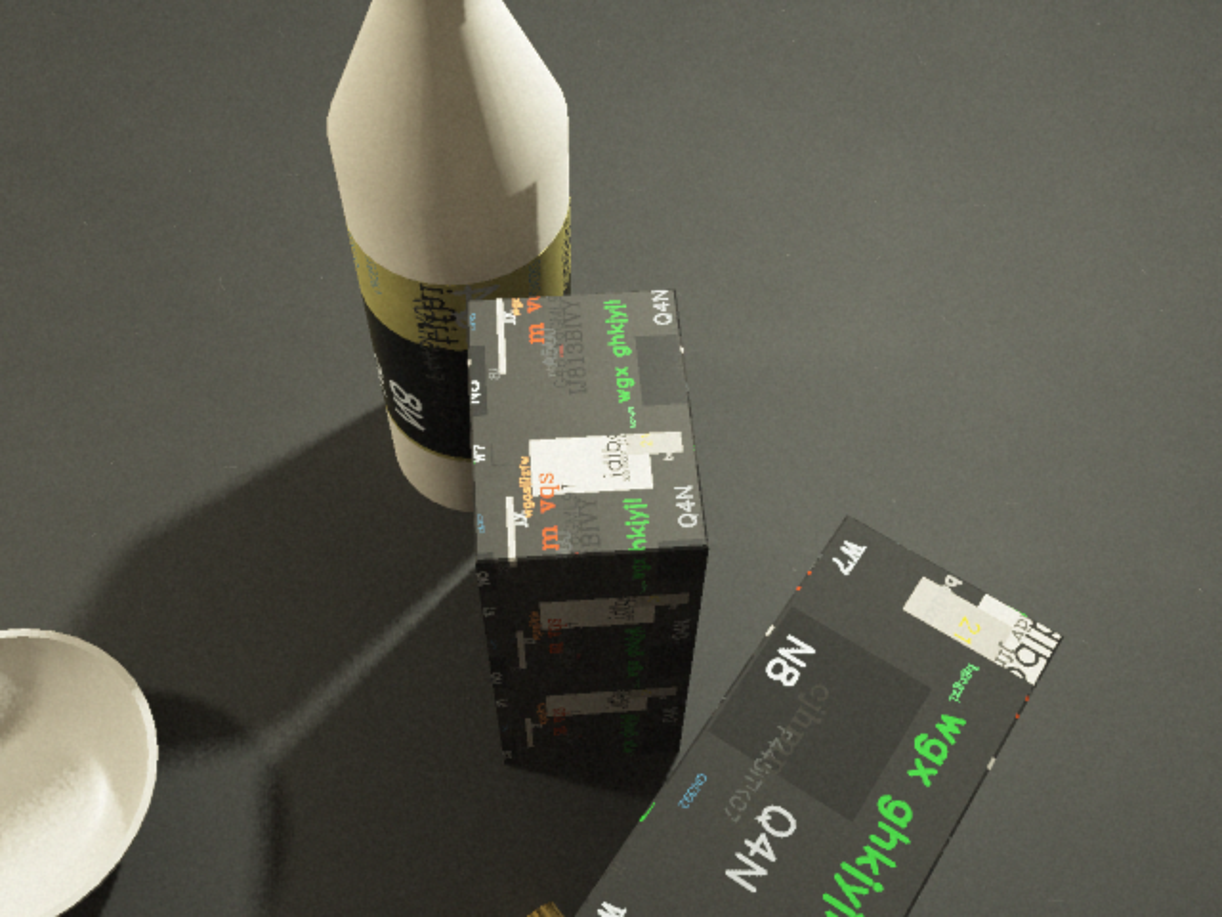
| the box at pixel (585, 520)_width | 0.07m |
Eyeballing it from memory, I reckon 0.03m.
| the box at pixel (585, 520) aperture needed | 0.07m |
